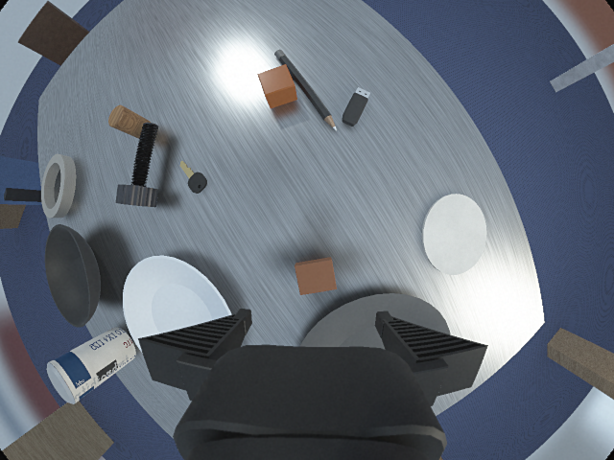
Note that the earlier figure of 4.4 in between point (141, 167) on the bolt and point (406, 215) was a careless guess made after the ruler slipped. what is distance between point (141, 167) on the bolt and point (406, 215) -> Roughly 10.8 in
